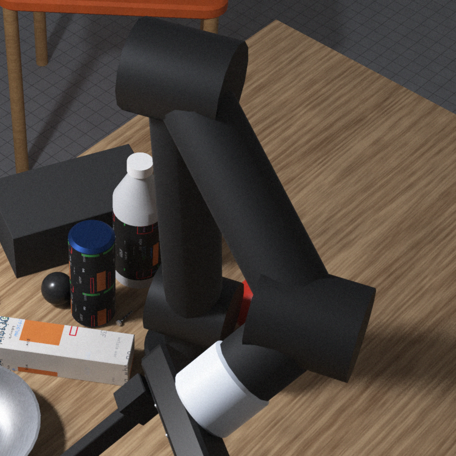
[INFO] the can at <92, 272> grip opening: 5 cm.
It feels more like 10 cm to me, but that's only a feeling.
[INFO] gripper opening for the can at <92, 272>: 5 cm.
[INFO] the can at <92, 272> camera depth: 137 cm.
